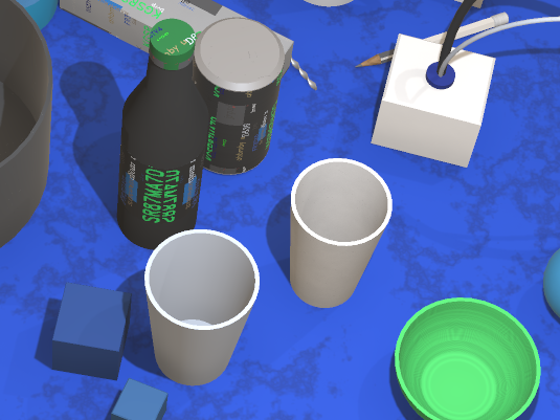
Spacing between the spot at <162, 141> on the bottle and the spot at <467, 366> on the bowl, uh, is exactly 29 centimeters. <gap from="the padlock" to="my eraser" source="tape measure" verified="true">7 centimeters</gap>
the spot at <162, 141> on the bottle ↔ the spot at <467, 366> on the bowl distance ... 29 centimeters
